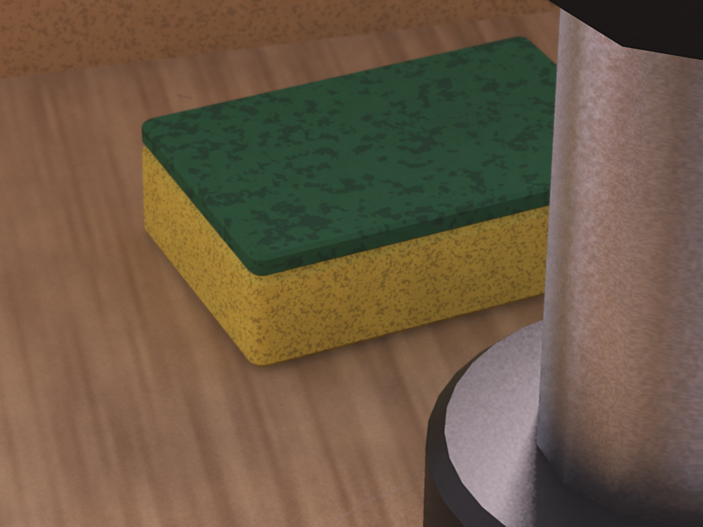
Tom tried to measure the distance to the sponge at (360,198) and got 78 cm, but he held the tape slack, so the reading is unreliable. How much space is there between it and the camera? 75.4 cm.
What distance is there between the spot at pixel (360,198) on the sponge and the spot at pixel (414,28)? 15.2 cm.
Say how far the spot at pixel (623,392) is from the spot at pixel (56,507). 14.5 cm.
